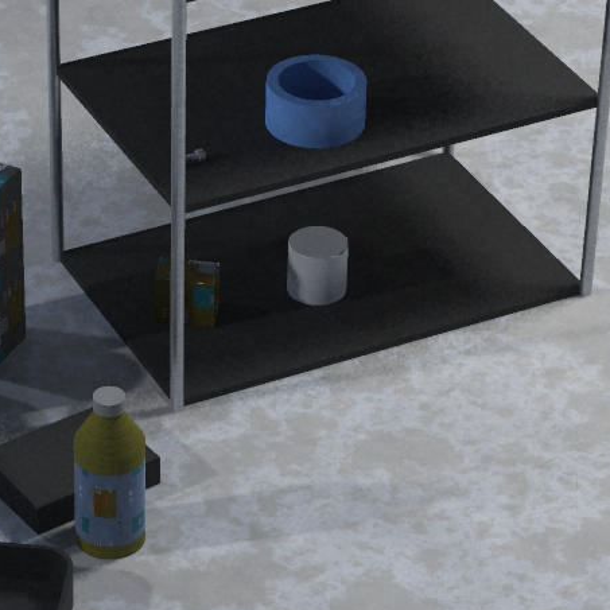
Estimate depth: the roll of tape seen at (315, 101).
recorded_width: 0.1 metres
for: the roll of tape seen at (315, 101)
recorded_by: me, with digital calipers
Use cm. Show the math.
Physical span = 10.0 cm (given)
Endpoints: (265, 101), (365, 101)
Span in pixels = 365 - 265 = 100 px
Focal length ~ 3160 px
Depth = focal length * physical span / span in pixels = 3160 * 10.0 / 100 = 316.0 cm
